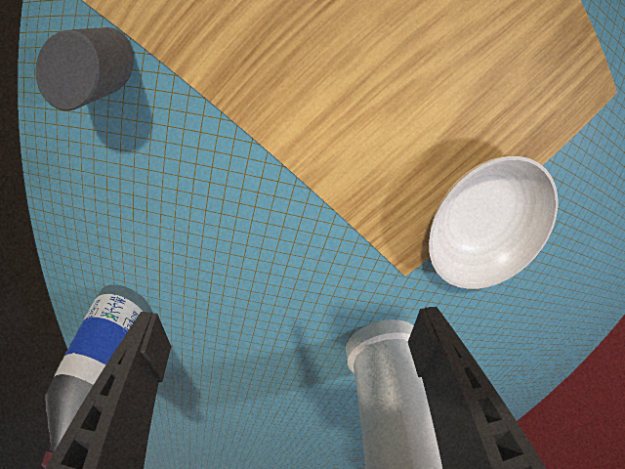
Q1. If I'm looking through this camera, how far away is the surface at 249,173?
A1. 0.258 m.

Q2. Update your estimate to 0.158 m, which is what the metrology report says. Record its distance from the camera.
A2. It's 0.158 m away.

